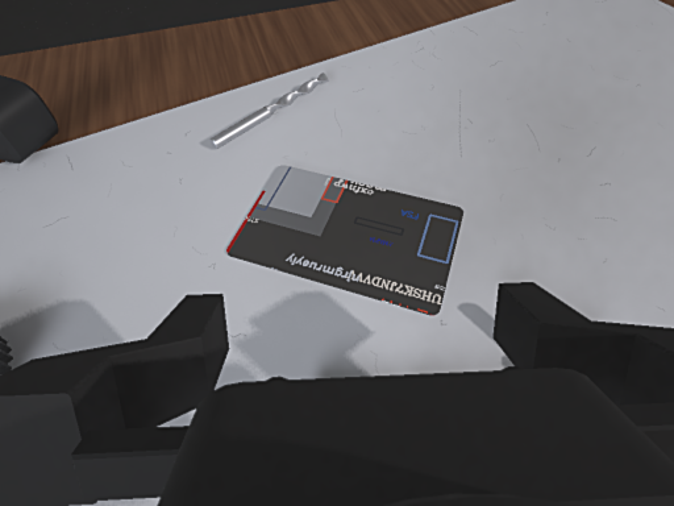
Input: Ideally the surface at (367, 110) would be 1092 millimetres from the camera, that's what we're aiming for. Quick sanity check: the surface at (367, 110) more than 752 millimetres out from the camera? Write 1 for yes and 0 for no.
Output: 0
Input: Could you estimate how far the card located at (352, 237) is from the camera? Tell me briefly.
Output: About 174 millimetres from the camera.
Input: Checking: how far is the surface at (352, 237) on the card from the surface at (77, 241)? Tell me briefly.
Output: That's roughly 113 millimetres.
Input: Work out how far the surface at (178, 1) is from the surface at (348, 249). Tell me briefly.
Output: Roughly 2238 millimetres in a straight line.
